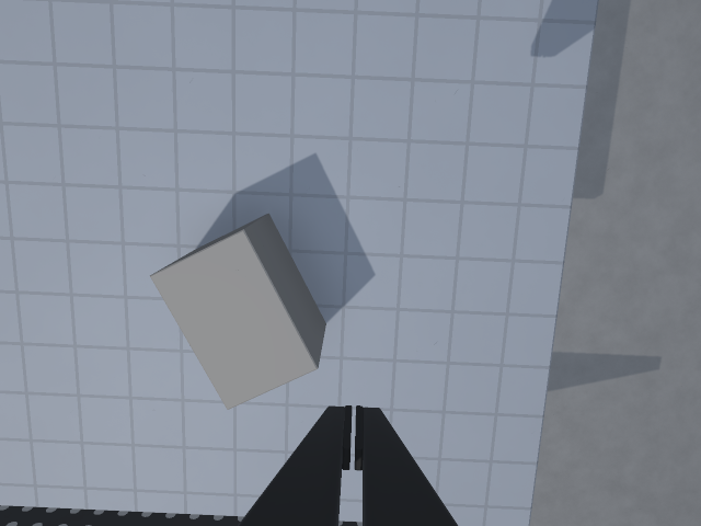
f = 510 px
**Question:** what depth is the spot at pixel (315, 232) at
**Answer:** Approximately 40 centimetres

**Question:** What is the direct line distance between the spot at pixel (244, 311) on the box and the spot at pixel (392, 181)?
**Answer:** Approximately 15.3 centimetres

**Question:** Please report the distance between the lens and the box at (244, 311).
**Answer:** Approximately 31.8 centimetres

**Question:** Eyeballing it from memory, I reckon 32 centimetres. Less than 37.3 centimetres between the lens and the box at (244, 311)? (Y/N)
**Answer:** Y

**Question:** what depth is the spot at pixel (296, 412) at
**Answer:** Approximately 43.1 centimetres

